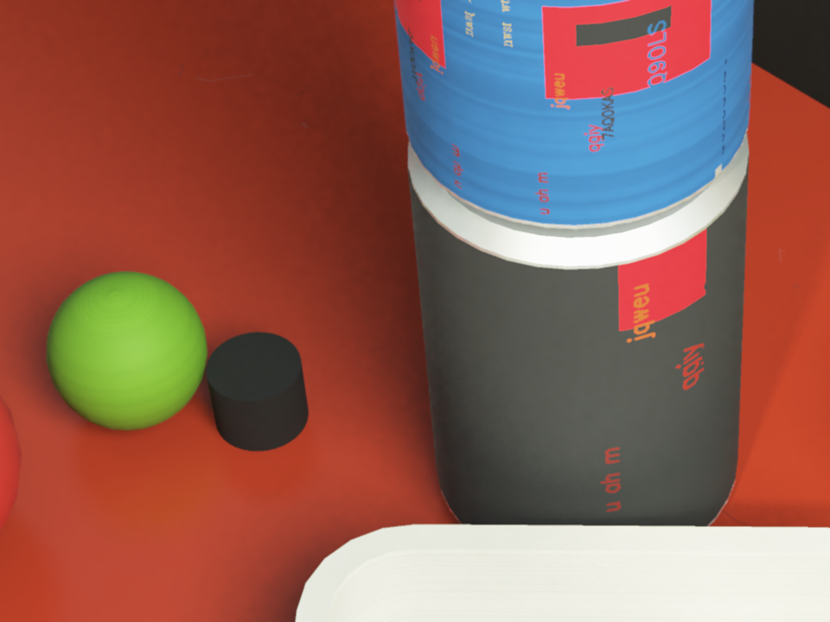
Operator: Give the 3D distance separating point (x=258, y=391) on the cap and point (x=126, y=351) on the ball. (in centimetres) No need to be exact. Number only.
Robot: 3
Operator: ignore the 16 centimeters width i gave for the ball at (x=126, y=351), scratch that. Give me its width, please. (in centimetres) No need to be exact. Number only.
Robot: 4
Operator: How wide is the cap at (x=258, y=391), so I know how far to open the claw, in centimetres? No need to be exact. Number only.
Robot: 2
